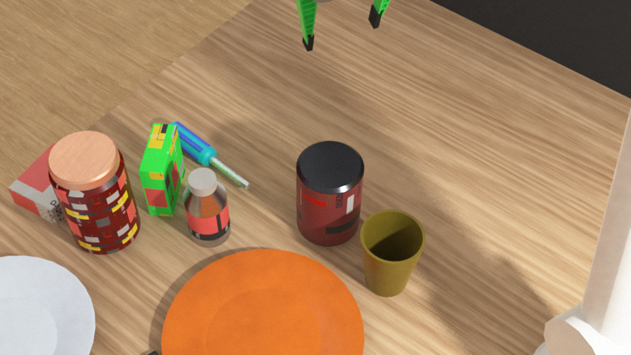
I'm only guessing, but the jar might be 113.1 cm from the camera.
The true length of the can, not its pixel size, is 12.5 cm.
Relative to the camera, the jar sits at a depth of 82.2 cm.
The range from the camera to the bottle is 86.6 cm.
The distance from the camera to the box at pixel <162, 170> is 88.3 cm.
